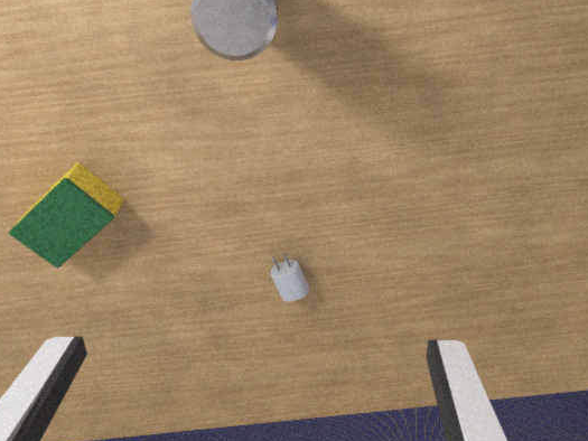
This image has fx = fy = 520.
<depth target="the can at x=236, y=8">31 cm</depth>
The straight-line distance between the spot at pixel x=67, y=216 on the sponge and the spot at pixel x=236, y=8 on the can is 28.2 cm.
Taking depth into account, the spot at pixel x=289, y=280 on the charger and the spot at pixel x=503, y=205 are 23.7 cm apart.
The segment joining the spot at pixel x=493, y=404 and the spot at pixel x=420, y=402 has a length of 155.8 cm.
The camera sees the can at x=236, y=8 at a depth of 31 cm.
